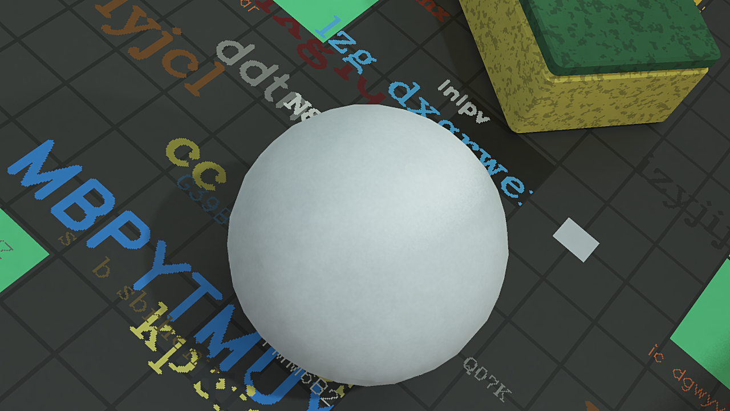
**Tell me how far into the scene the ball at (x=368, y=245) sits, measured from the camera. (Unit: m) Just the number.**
0.236

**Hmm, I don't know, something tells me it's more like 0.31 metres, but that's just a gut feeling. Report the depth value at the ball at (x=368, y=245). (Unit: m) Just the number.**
0.236

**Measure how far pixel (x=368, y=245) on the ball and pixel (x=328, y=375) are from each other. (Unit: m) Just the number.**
0.039

